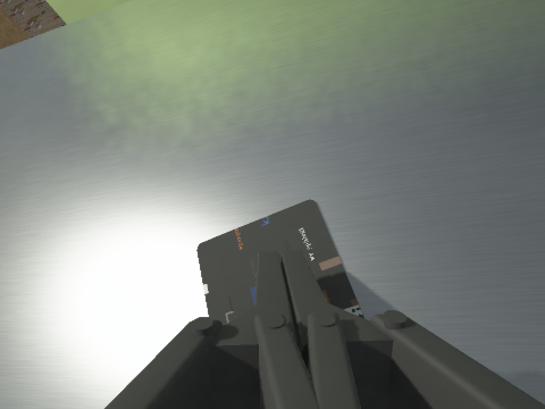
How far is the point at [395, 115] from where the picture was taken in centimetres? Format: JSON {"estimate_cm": 15}
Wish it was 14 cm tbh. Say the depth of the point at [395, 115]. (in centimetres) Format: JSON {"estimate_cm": 15}
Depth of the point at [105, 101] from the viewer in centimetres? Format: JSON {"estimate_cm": 21}
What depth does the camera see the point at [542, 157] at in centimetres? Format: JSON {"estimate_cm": 12}
